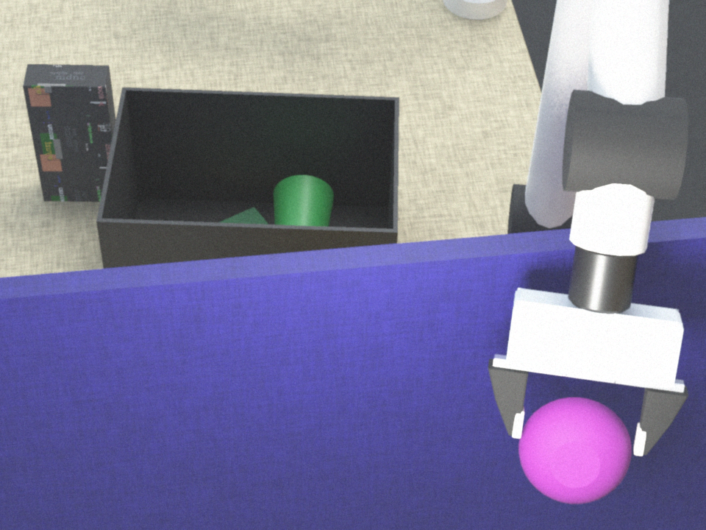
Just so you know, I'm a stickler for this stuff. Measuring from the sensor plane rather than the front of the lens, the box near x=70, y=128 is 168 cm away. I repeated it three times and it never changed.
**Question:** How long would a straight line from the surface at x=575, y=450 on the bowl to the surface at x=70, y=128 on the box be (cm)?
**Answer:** ~81.2 cm.

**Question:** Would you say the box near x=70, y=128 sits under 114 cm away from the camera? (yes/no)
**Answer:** No.

